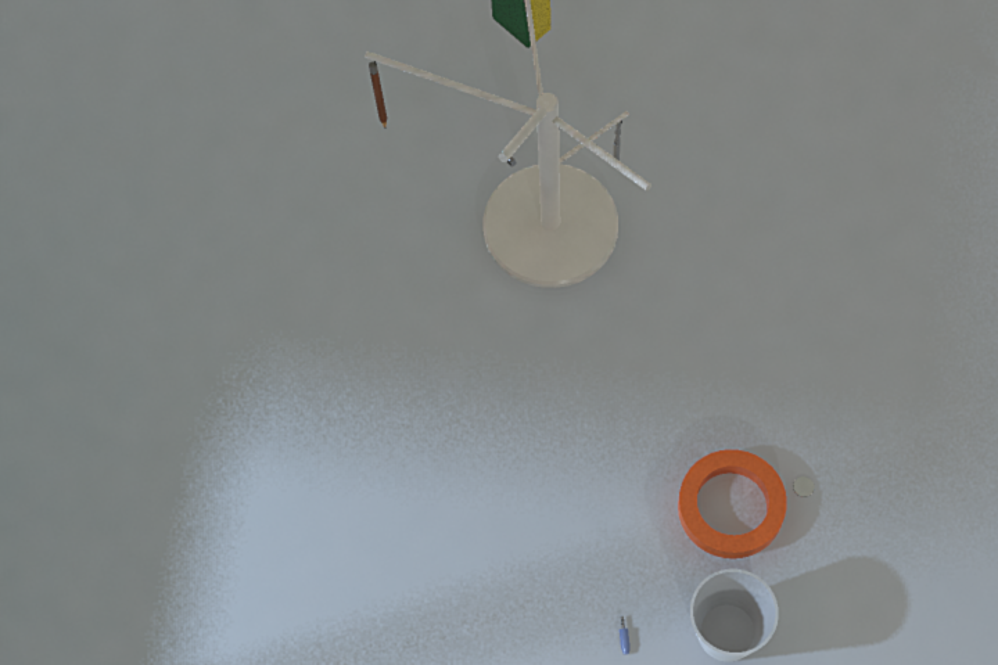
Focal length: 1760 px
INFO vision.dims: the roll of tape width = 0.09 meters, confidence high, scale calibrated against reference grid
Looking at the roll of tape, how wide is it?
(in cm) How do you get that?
True size = 9.0 cm, as given
There's nothing to calculate: the width is 9.0 cm.
